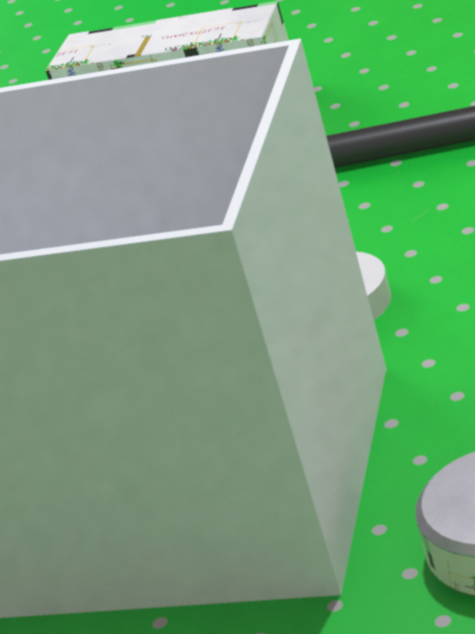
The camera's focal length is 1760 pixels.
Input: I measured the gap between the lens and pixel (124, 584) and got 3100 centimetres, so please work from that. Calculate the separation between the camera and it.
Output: I think there's been a mix-up: it looks like 92.7 centimetres, not 3100 centimetres.
